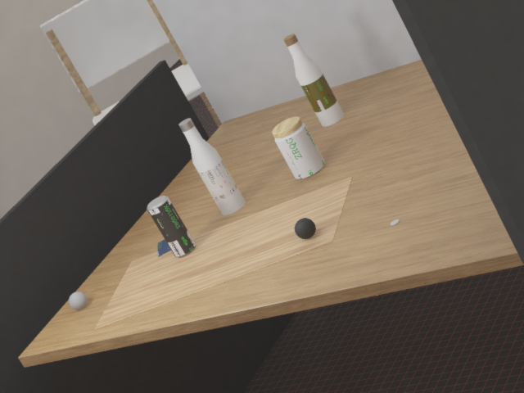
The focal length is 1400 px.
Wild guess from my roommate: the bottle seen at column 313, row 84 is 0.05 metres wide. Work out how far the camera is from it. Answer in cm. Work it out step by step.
Physical size ≈ 5.6 cm
Edges: (301, 84), (322, 73)
Size in the image = √((322 − 301)² + (84 − 73)²) = 24 px
Distance from the camera = focal length × physical size ÷ size in the image = 1400 × 5.6 ÷ 24 = 326.7 cm
